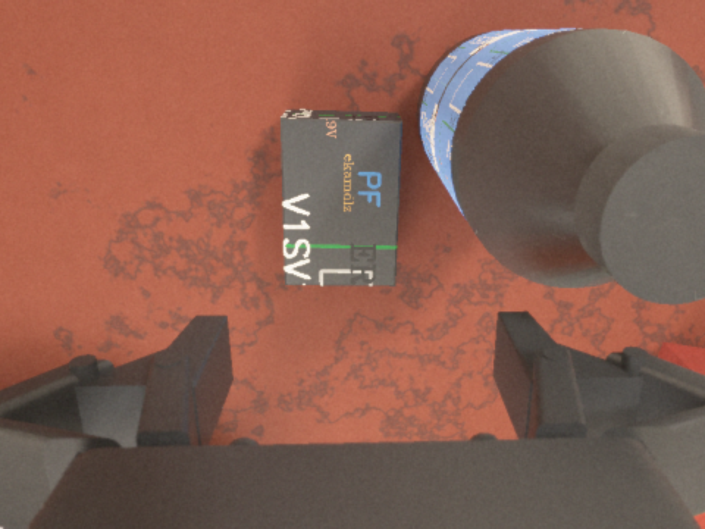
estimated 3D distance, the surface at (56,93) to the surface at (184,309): 99 mm
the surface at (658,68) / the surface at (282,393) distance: 214 mm
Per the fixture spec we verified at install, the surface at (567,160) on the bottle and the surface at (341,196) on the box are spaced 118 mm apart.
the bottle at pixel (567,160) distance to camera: 119 mm
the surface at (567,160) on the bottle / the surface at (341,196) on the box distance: 118 mm
